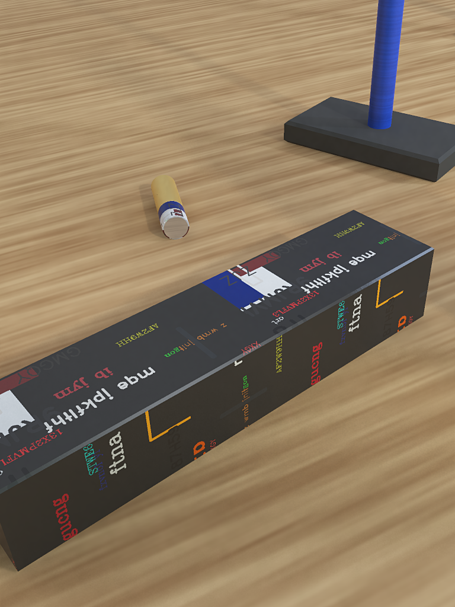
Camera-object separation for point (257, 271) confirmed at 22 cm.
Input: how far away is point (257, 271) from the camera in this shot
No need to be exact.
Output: 22 cm
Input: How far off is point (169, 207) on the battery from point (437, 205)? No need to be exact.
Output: around 12 cm
